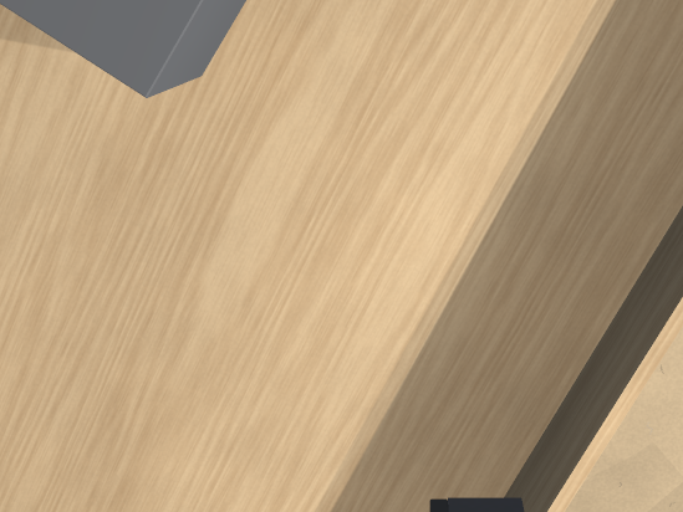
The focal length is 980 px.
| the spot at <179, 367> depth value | 244 mm |
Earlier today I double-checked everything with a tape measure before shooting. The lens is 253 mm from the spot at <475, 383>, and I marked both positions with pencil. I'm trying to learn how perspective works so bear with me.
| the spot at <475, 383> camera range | 253 mm |
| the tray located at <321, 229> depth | 246 mm |
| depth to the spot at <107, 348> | 262 mm |
